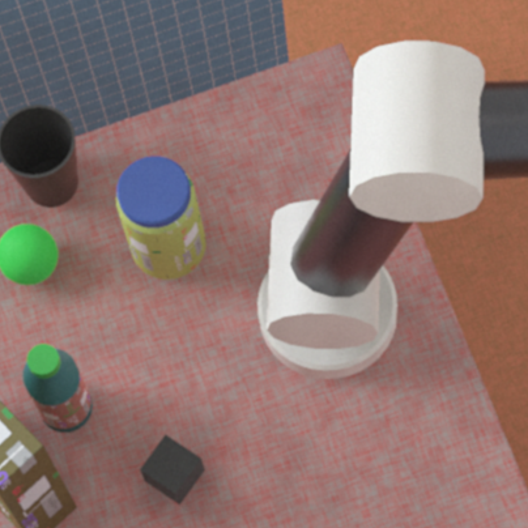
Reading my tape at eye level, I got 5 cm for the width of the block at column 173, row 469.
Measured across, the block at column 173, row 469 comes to 5 cm.
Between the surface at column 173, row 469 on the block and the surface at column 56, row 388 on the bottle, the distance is 14 cm.
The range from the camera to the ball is 217 cm.
